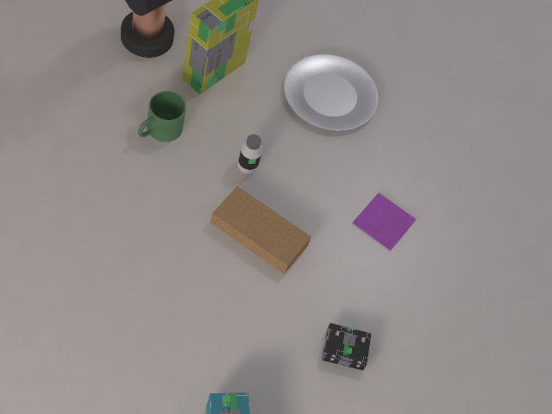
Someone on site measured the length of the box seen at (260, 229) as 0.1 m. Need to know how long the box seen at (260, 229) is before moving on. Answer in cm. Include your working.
Actual span = 10.0 cm (as stated)
There's nothing to calculate: the length is 10.0 cm.
